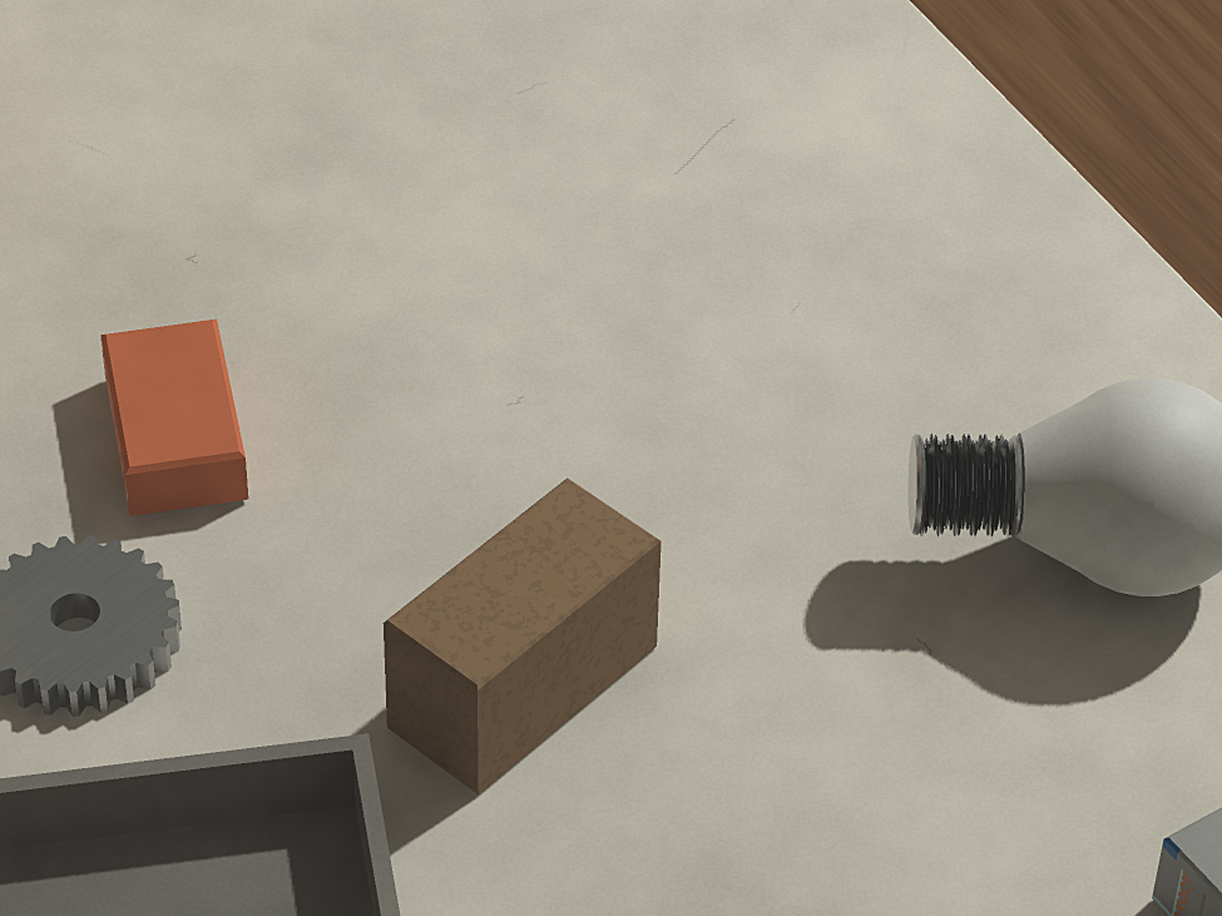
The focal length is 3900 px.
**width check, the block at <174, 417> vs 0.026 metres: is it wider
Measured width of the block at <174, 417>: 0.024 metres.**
no

